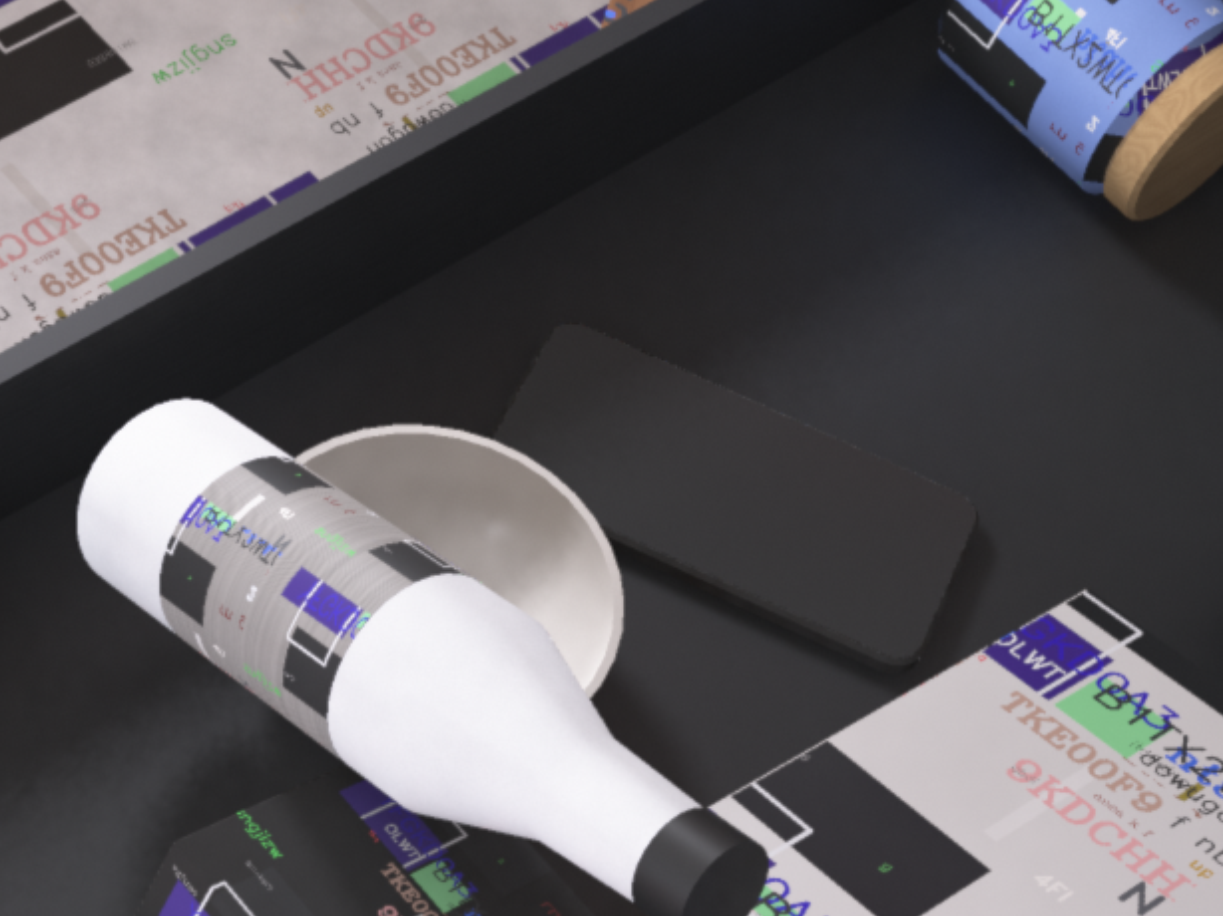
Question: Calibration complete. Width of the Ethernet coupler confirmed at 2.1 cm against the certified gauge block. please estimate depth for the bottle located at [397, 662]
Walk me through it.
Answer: Physical span ≈ 5.8 cm
Endpoints: (364, 775), (487, 589)
Span in pixels = sqrt((487 - 364)^2 + (775 - 589)^2) = 223 px
Focal length ≈ 2750 px
Distance from the camera = focal length * physical span / span in pixels = 2750 * 5.8 / 223 = 71.5 cm
